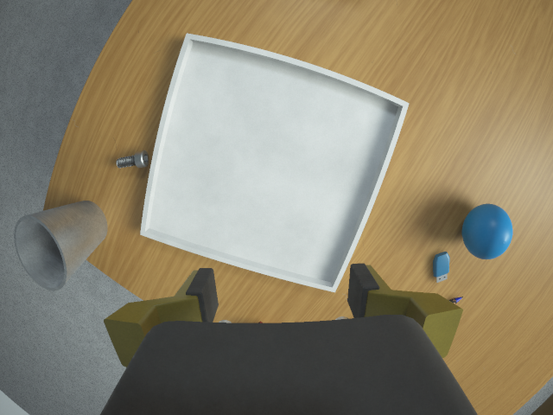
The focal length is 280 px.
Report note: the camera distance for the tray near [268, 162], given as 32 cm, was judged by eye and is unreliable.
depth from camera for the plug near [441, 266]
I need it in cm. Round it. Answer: ~26 cm.
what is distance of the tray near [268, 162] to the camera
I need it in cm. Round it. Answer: ~24 cm.
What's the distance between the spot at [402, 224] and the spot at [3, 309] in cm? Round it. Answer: ~262 cm.
